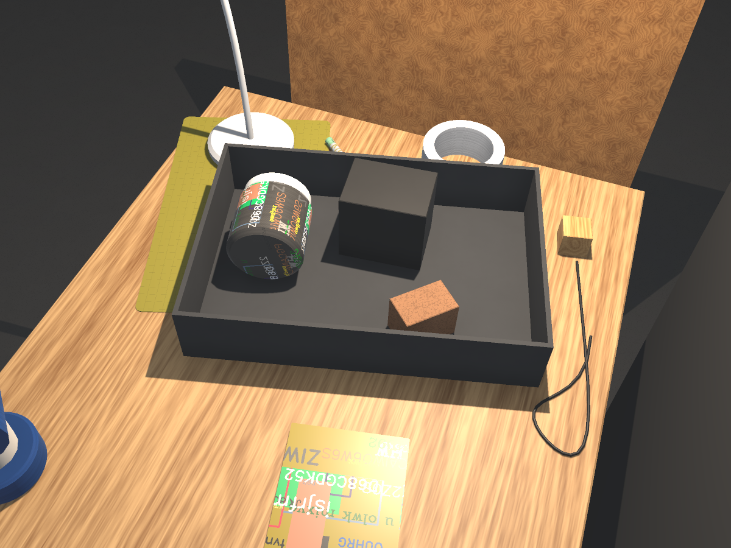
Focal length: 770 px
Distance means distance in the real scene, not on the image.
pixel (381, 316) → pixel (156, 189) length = 34.9 cm.
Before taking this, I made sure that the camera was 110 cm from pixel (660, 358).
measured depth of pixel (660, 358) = 110 cm.
